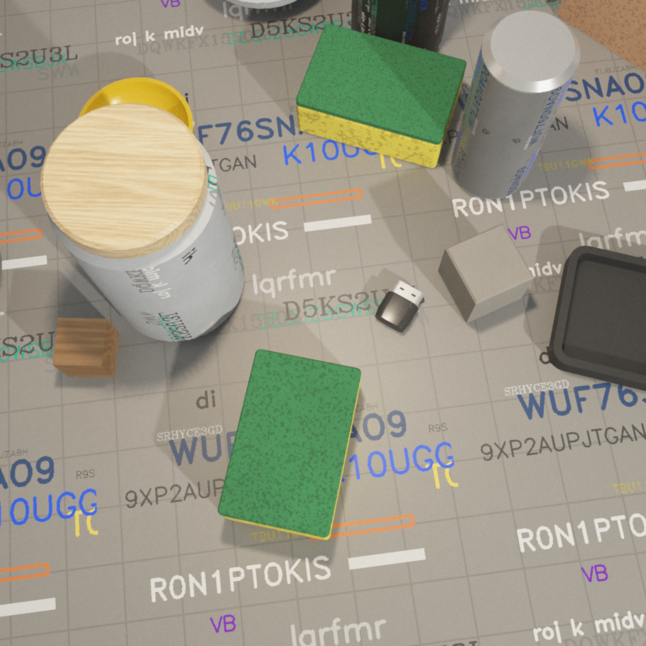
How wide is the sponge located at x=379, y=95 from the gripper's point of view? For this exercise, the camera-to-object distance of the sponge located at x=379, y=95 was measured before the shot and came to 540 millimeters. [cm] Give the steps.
Distance ≈ 54.0 cm (given)
Endpoints: (305, 73), (451, 115)
Apparent span = √((451 − 305)² + (115 − 73)²) = 152 px
Focal length ≈ 810 px
Actual span = distance × apparent span ÷ focal length = 54.0 × 152 ÷ 810 = 10.1 cm
